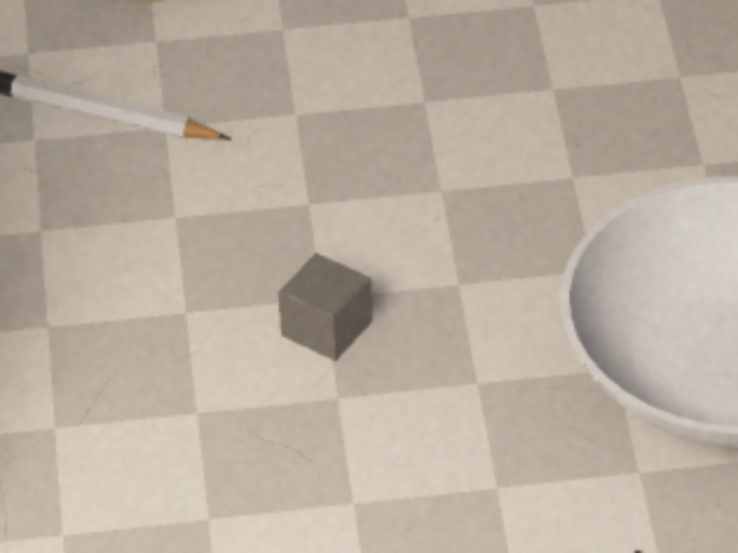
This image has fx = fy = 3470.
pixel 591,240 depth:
1165 millimeters
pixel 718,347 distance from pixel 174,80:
238 millimeters
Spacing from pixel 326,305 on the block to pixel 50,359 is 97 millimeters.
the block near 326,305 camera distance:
1159 millimeters
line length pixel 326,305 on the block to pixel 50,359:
97 millimeters
